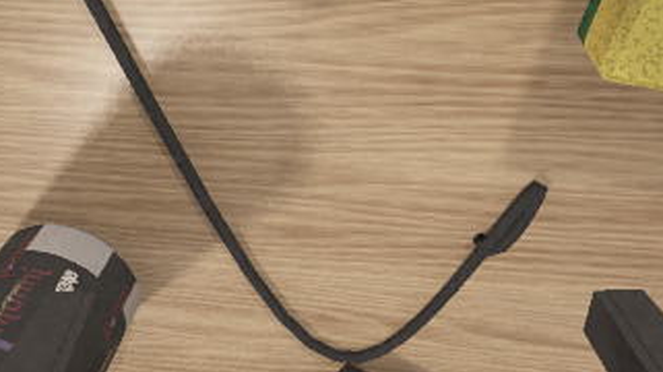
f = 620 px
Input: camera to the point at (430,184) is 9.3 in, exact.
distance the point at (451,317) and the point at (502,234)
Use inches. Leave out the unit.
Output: 2.1
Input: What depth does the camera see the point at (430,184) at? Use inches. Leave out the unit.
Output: 9.3
